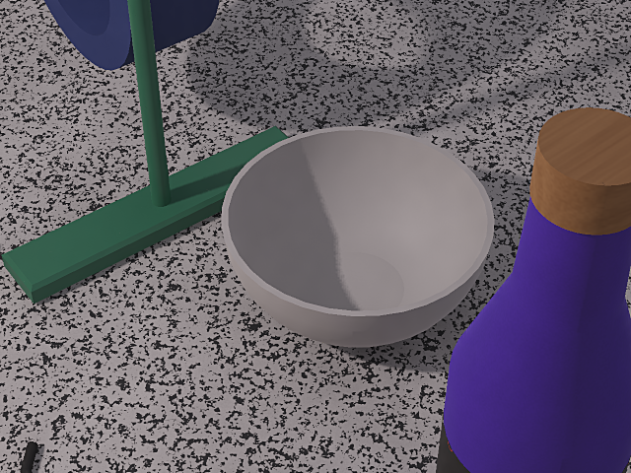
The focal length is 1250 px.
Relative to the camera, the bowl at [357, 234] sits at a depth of 61.1 centimeters.
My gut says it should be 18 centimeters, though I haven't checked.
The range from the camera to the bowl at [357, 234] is 61.1 centimeters.
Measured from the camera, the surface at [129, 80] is 70.6 centimeters away.
